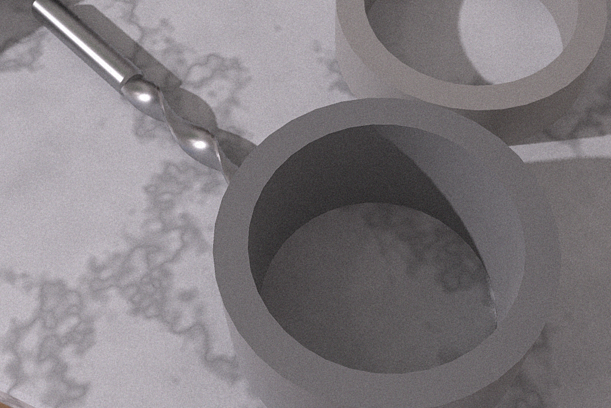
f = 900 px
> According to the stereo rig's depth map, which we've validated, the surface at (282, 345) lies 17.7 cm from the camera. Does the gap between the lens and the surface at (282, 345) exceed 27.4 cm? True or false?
False.
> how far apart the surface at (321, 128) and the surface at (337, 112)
Approximately 0.6 cm.
